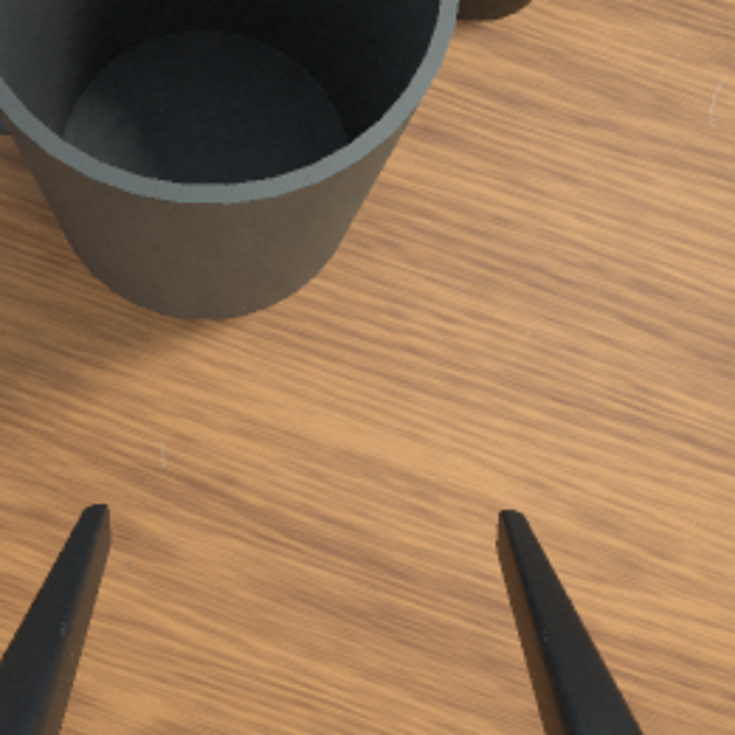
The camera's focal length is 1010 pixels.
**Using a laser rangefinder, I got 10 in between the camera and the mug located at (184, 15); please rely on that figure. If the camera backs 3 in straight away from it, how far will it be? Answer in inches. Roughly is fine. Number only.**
13

